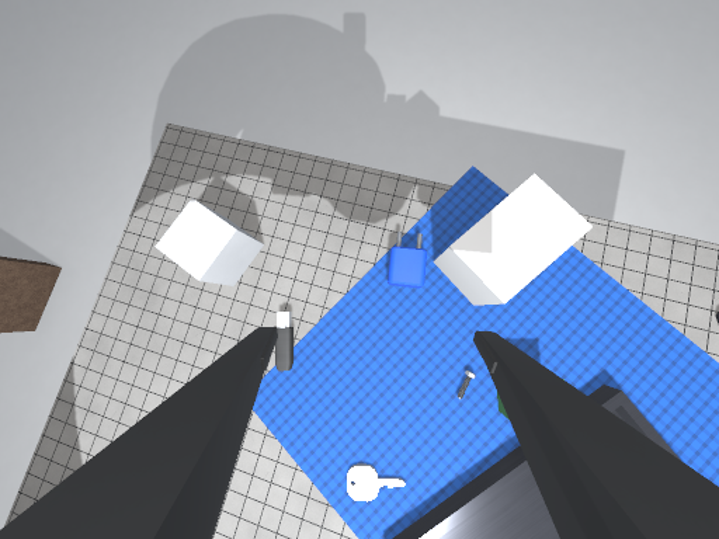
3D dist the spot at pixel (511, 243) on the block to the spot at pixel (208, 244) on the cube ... 9.5 inches
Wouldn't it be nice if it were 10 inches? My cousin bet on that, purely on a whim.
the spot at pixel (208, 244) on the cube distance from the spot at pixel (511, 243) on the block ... 9.5 inches
